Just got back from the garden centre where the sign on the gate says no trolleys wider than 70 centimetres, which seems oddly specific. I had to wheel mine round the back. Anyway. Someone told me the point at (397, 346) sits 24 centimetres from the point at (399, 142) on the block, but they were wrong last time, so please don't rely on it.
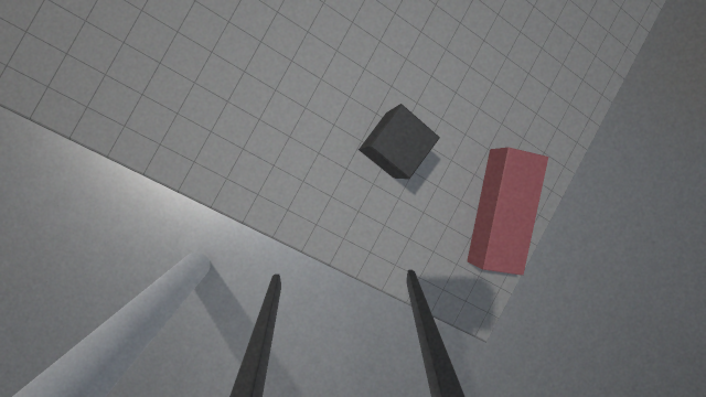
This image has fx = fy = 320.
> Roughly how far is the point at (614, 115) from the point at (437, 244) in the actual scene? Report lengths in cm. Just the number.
158.3
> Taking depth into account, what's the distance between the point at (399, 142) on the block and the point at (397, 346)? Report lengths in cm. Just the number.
123
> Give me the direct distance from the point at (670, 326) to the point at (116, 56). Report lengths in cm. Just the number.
223.2
